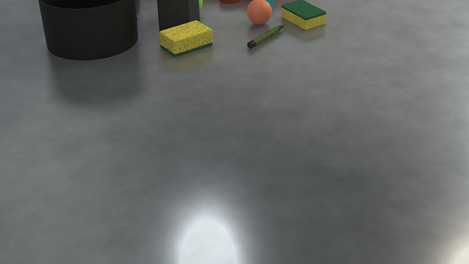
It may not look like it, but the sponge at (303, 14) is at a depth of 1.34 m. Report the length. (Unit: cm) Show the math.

Depth ≈ 134.0 cm (as stated)
Edges: (283, 4), (322, 24)
Size in the image = √((322 − 283)² + (24 − 4)²) = 44 px
Focal length ≈ 750 px
Physical size = depth × size in the image ÷ focal length = 134.0 × 44 ÷ 750 = 7.9 cm
